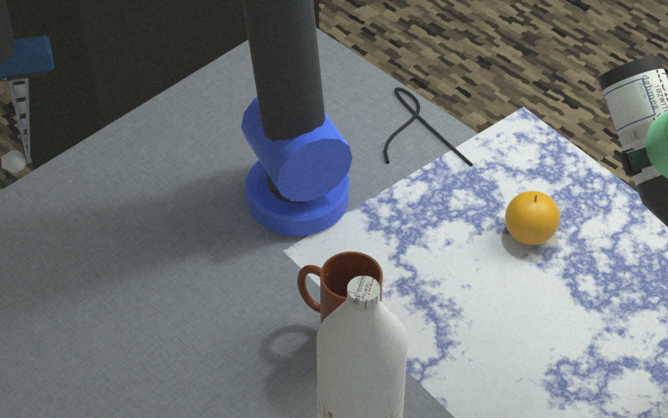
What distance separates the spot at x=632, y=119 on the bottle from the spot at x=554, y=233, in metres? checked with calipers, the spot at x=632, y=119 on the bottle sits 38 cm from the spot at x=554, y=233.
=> 0.38 m.
